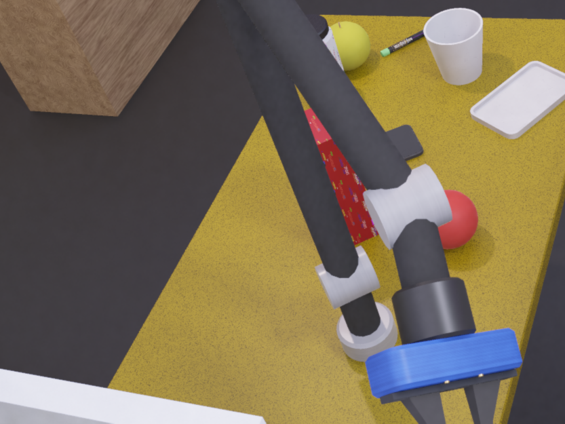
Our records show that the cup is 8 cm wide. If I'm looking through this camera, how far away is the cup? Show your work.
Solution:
True size ~ 8.0 cm (as stated)
Opposite edges: (429, 46), (481, 46)
Size in pixels = 481 - 429 = 52 px
Focal length ~ 980 px
Depth = focal length * true size / size in pixels = 980 * 8.0 / 52 = 150.8 cm
